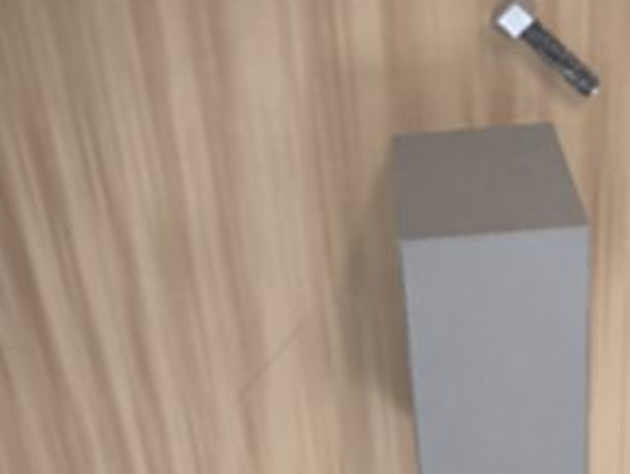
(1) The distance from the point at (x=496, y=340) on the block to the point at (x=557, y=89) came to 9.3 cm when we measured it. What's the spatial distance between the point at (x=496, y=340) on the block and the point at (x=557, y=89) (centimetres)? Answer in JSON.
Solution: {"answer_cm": 9.3}
